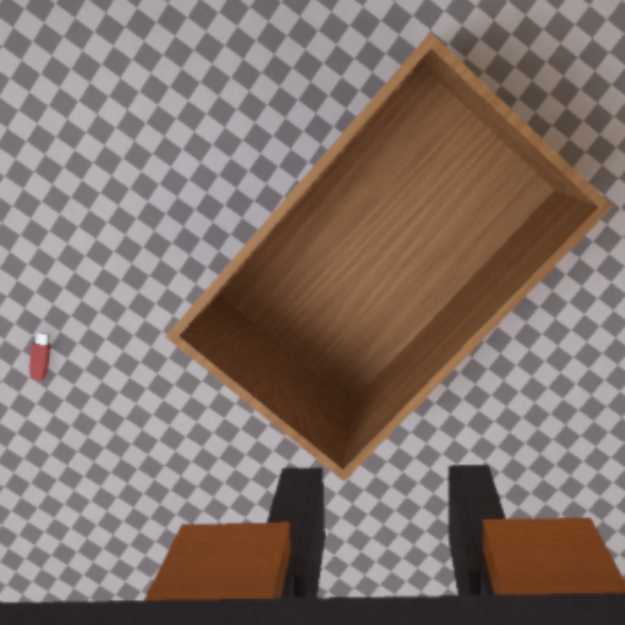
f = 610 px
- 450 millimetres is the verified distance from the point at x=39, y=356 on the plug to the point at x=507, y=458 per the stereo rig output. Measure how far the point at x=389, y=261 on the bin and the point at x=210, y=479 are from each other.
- around 280 millimetres
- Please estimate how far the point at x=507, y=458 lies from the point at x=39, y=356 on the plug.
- 450 millimetres
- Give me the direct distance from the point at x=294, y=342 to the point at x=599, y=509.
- around 341 millimetres
